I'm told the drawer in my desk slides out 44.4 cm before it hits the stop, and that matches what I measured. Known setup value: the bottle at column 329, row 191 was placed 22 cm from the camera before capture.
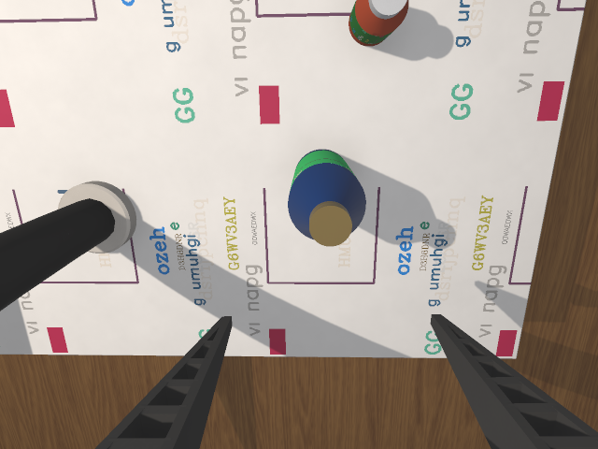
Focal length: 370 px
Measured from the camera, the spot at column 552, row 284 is 93.5 cm away.
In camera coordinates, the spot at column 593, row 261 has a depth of 91.3 cm.
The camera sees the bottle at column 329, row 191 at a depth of 22 cm.
